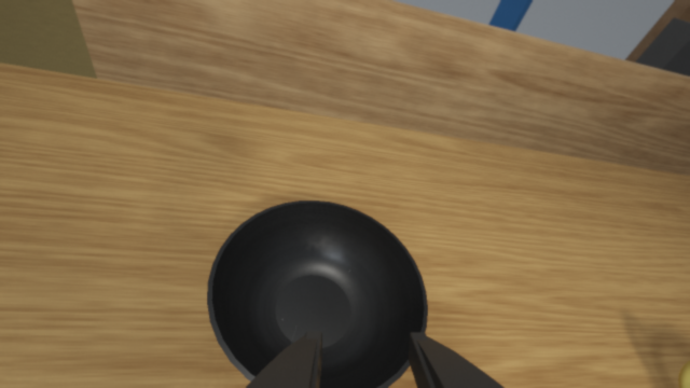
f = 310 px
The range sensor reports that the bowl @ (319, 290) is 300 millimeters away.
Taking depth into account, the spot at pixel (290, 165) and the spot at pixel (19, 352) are 299 millimeters apart.
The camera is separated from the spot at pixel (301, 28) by 650 millimeters.
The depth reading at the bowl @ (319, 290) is 300 millimeters.
